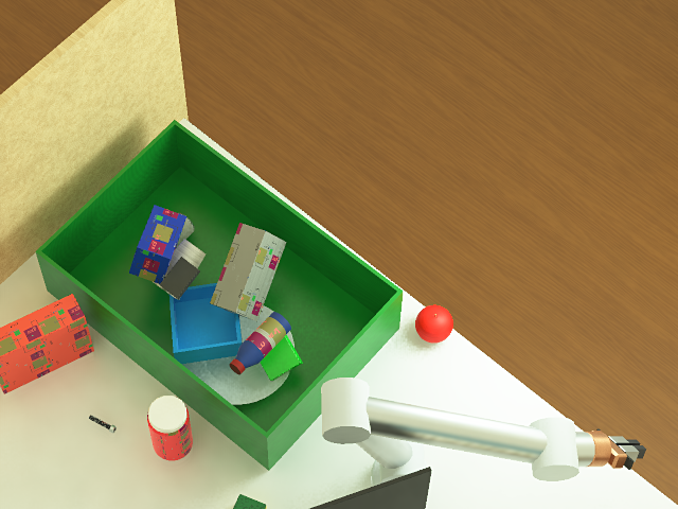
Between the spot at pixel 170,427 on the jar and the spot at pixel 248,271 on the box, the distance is 35 cm.
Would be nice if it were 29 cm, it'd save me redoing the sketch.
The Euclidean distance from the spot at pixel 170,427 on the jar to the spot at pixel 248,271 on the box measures 35 cm.
